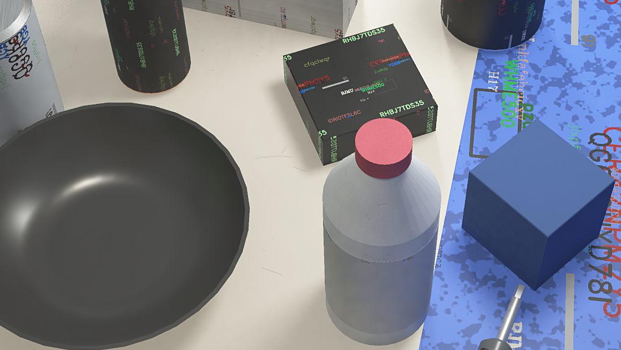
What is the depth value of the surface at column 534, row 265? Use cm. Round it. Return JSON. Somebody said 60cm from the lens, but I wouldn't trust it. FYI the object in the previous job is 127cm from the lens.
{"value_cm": 77}
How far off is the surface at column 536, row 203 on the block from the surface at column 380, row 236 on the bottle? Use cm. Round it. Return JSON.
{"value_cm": 13}
